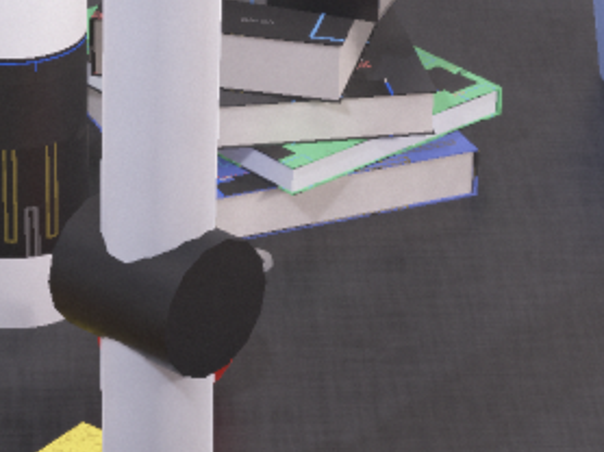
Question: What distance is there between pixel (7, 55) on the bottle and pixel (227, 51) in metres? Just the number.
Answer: 0.2

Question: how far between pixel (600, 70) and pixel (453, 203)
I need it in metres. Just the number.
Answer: 0.2

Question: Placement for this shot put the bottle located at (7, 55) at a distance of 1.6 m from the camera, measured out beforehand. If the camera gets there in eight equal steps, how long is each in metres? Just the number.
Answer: 0.2

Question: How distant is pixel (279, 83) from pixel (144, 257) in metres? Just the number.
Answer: 0.4

